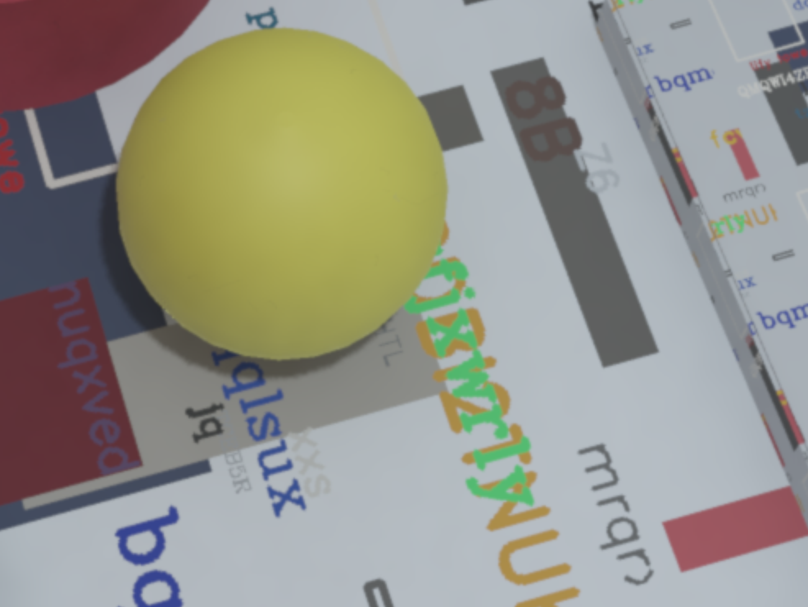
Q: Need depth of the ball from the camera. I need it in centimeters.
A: 45.4cm
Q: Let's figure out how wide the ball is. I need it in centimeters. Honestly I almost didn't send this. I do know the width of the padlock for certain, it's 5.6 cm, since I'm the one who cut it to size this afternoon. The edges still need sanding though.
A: 6.5cm
